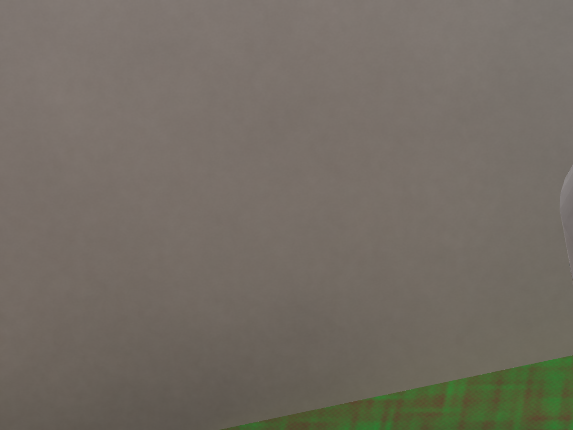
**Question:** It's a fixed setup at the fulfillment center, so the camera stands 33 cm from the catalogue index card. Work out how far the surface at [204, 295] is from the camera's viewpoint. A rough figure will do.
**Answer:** ~60 cm

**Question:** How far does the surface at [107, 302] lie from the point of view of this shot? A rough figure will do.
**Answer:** ~60 cm

